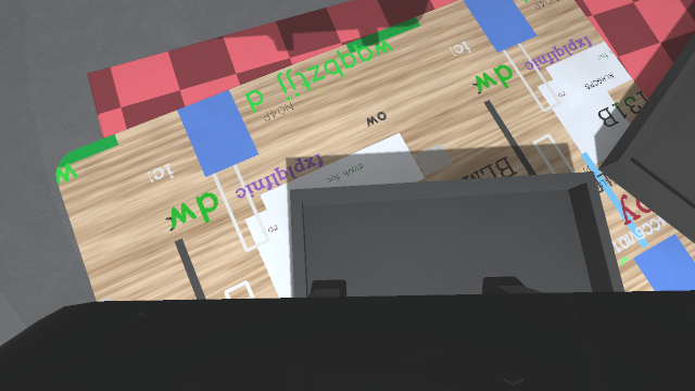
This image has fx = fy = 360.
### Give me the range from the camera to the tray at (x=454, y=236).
24.5 cm

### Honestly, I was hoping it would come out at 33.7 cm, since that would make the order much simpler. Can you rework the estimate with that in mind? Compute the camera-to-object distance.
24.5 cm

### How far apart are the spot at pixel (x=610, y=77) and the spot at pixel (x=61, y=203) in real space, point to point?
124.8 cm

